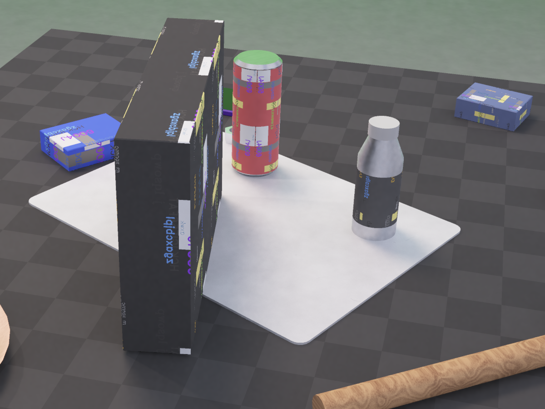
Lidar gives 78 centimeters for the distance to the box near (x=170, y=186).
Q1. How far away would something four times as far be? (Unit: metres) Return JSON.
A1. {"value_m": 3.12}

